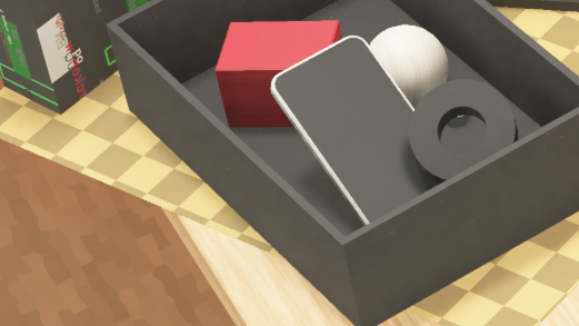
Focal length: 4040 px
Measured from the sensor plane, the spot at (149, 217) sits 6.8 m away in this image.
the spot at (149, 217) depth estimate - 6.8 m.
